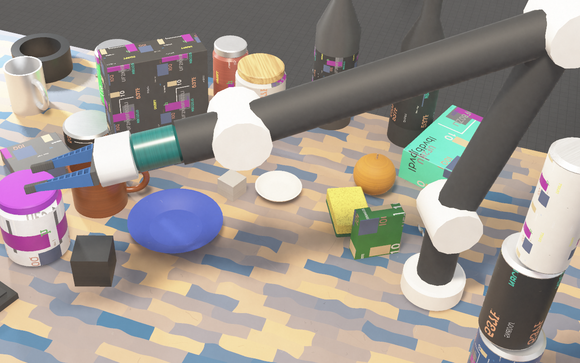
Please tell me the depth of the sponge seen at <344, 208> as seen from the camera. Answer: 116.5 cm
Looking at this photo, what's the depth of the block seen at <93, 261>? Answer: 102.3 cm
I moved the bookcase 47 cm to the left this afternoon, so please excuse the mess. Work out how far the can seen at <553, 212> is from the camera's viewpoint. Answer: 69.3 cm
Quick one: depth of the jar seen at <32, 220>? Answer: 101.7 cm
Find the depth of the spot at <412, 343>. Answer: 100.6 cm
